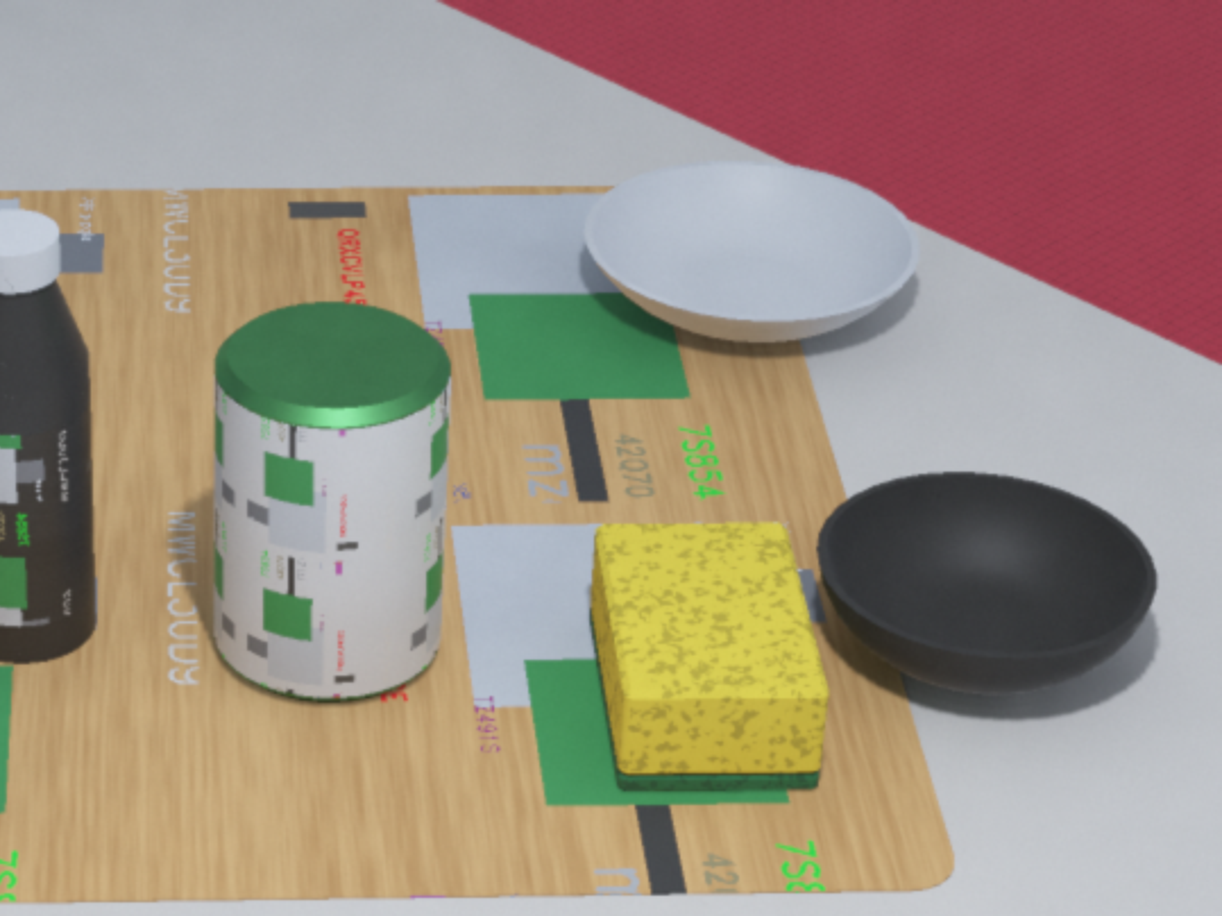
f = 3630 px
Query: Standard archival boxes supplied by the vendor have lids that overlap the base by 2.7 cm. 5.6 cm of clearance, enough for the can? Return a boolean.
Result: false
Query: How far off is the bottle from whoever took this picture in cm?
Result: Roughly 113.2 cm.
